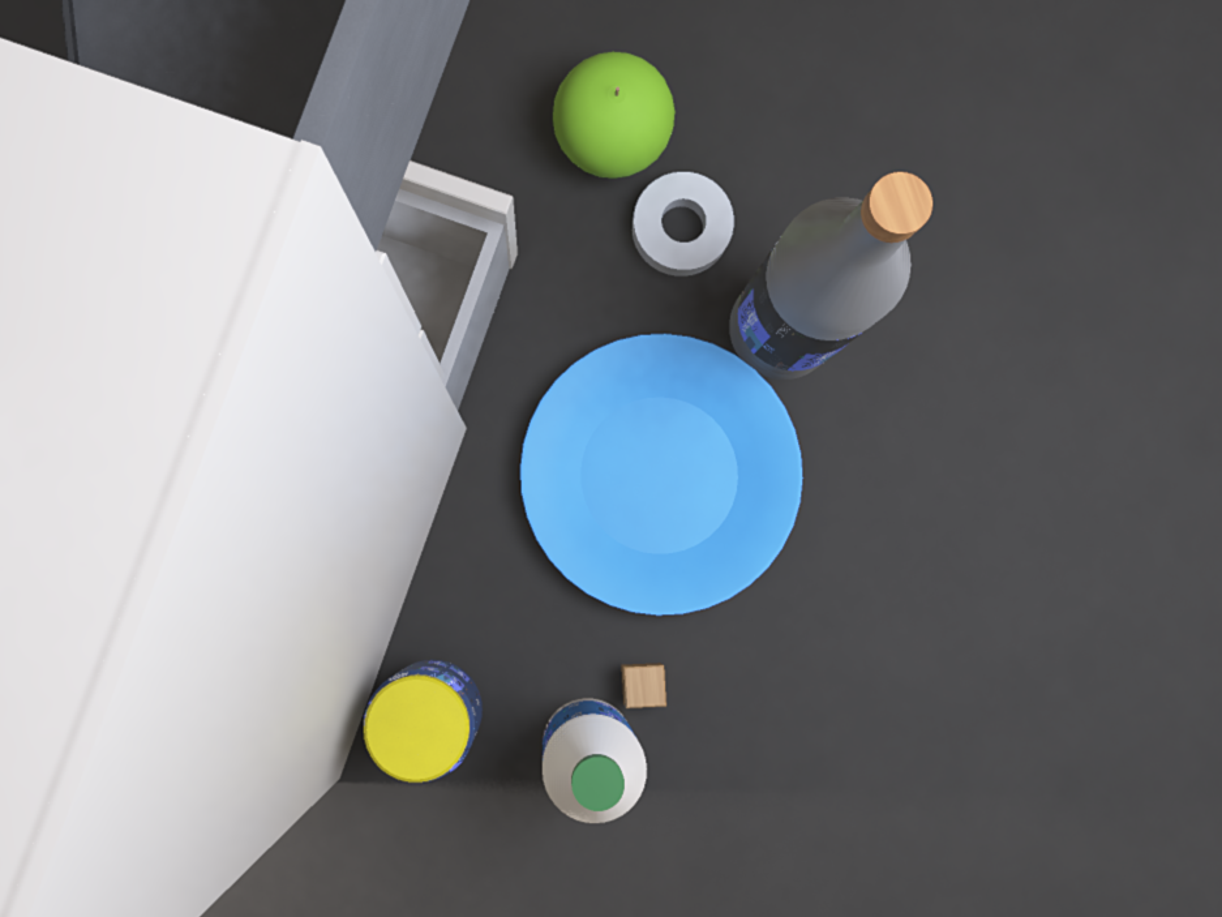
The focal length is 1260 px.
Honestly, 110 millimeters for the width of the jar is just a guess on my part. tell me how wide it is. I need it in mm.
67 mm
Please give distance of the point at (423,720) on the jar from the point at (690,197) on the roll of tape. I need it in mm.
408 mm
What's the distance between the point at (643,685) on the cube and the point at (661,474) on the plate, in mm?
148 mm
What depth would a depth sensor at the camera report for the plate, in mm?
890 mm
